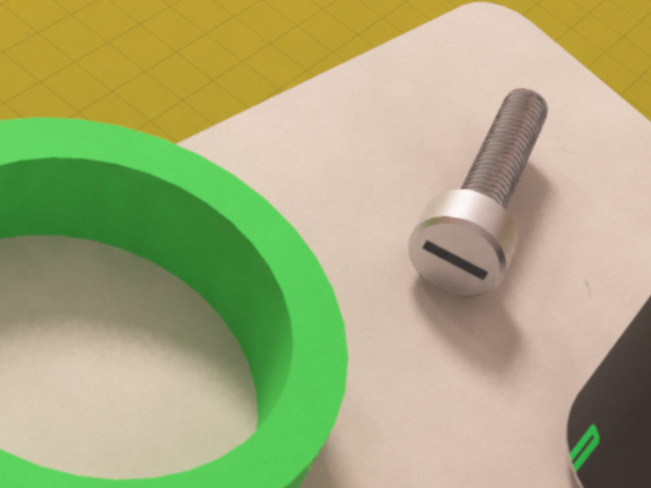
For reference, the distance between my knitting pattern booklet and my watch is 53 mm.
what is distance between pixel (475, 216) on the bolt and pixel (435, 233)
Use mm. 10
